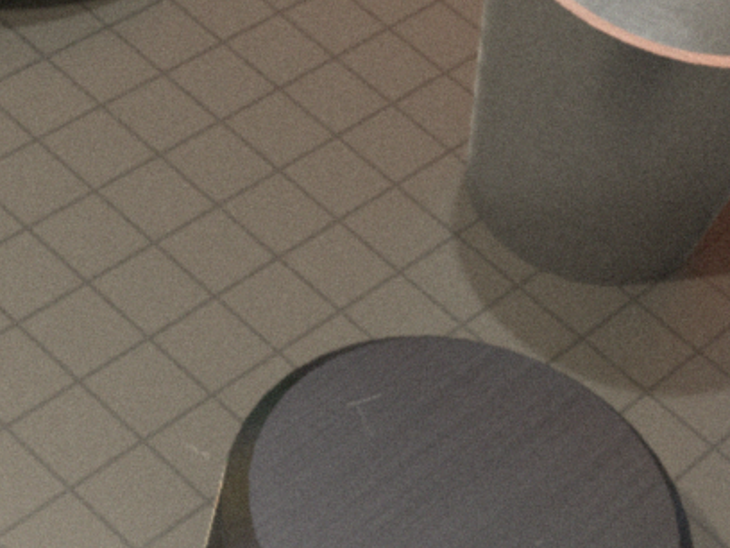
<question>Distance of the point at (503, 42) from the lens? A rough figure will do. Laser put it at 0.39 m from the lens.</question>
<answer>0.39 m</answer>
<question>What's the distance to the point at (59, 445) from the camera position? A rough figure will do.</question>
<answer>0.37 m</answer>
